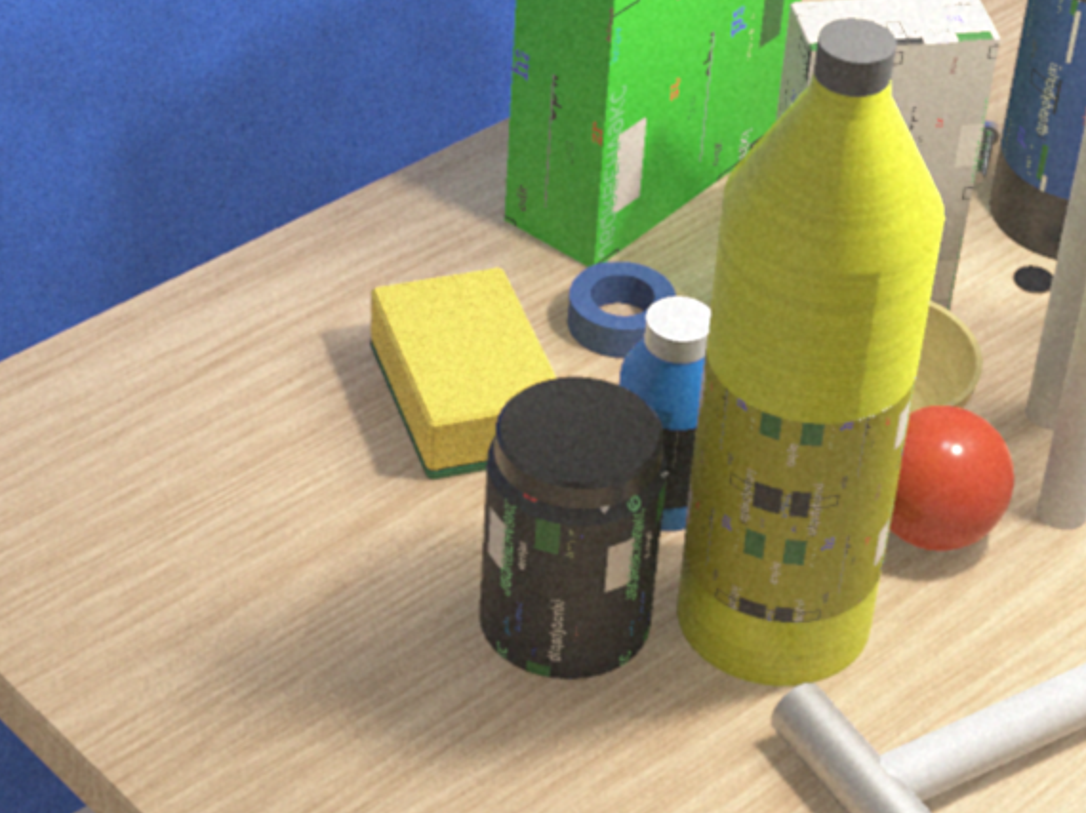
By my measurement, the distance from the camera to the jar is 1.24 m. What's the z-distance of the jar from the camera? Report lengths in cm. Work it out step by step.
Distance from the camera = 124.0 cm, as given
No estimate is needed, so the answer is 124.0 cm.
